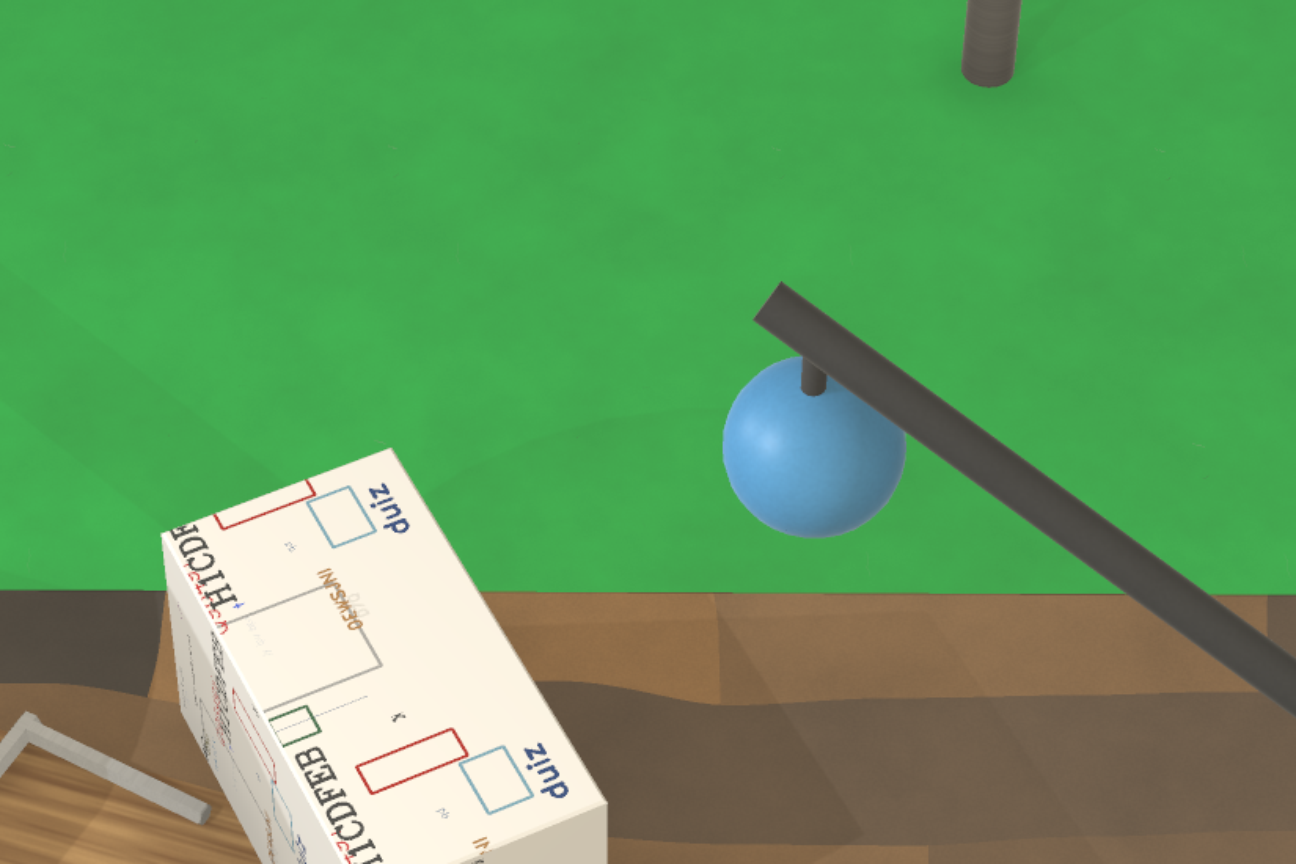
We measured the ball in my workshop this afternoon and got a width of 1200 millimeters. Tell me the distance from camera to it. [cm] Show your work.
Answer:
1200 millimeters can't be right, so I'll go by the picture.
True size ≈ 2.6 cm
Edges: (733, 403), (879, 510)
Apparent size = √((879 − 733)² + (510 − 403)²) = 181 px
Focal length ≈ 4220 px
Depth = focal length × true size ÷ apparent size = 4220 × 2.6 ÷ 181 = 60.6 cm
